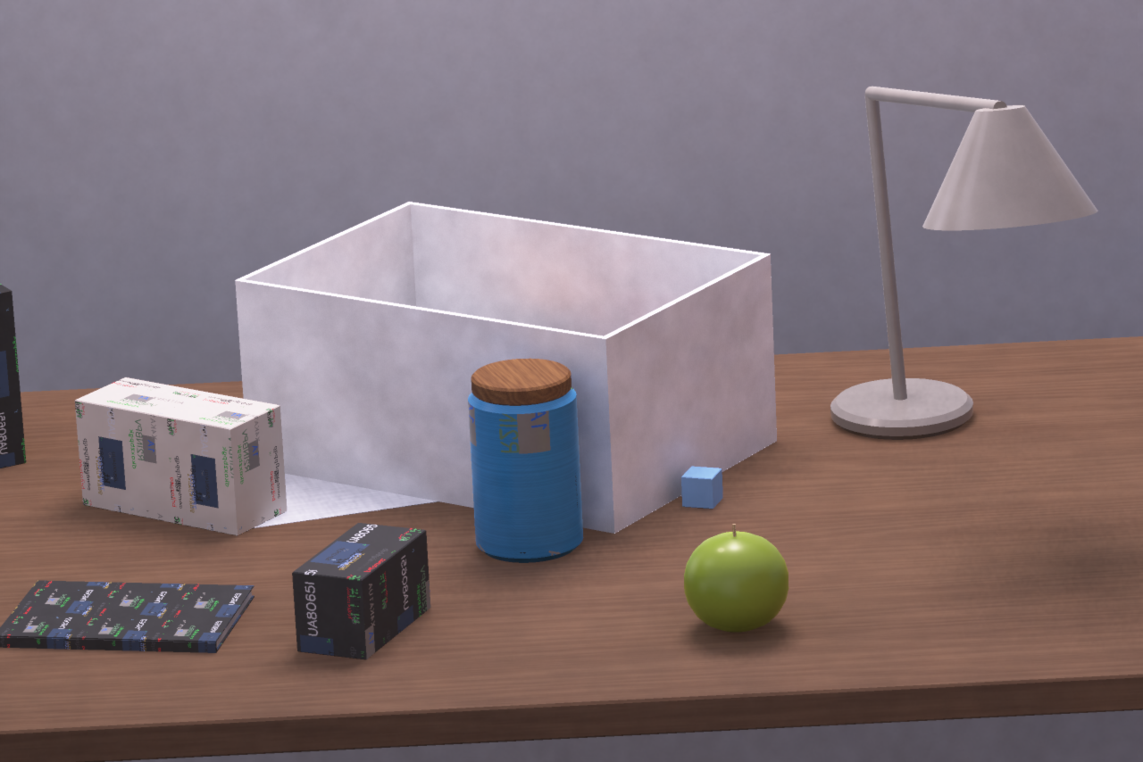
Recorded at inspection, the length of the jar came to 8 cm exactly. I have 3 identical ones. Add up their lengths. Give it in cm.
24 cm
